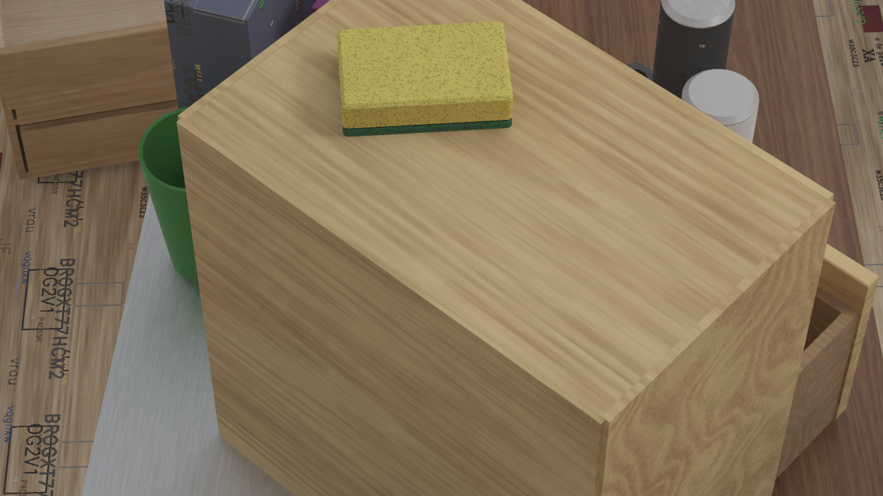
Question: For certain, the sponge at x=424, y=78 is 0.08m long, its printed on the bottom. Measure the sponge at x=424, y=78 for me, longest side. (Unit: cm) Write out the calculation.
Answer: True size ≈ 8.0 cm (given)
There's nothing to calculate: the length is 8.0 cm.
